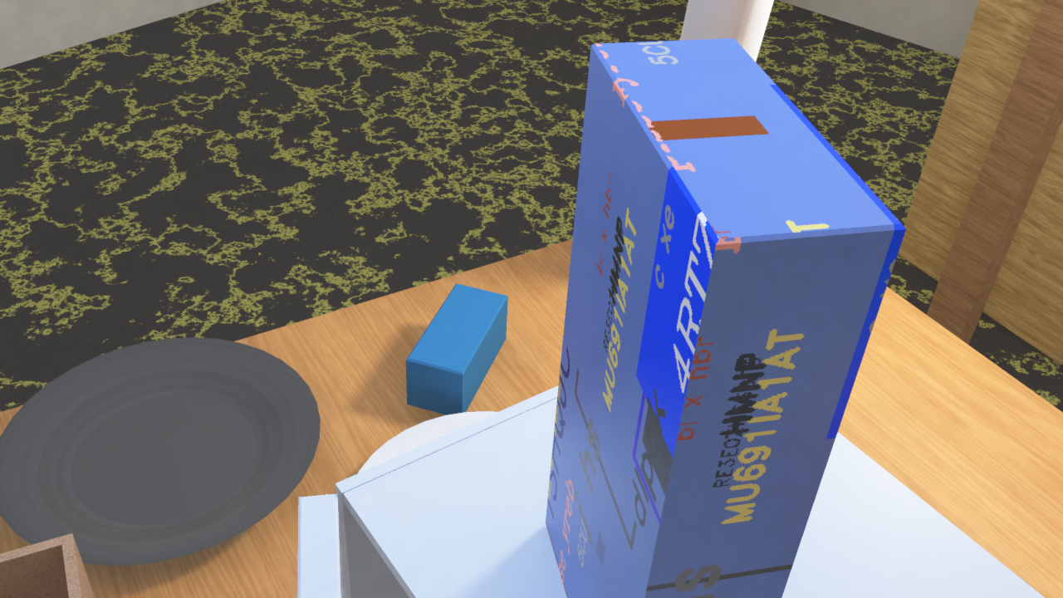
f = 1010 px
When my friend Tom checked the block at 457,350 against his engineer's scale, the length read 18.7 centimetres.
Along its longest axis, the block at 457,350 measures 18.7 centimetres.
